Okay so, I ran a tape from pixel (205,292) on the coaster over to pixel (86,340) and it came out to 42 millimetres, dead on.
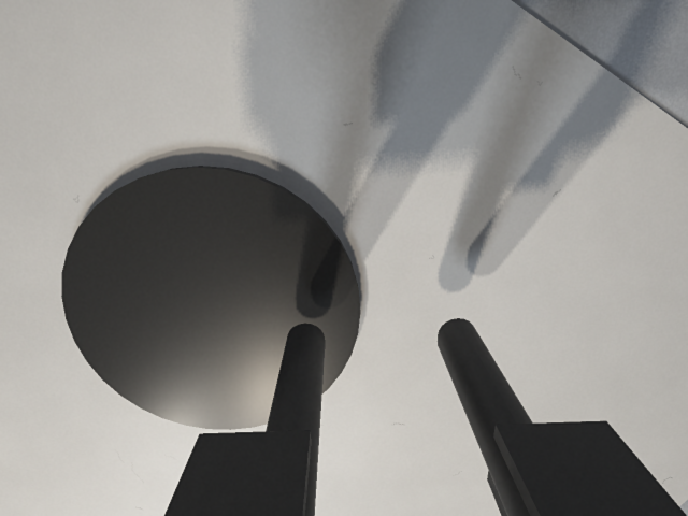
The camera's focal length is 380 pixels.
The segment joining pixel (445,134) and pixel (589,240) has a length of 59 millimetres.
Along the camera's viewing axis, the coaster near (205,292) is 116 millimetres out.
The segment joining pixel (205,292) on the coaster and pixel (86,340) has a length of 42 millimetres.
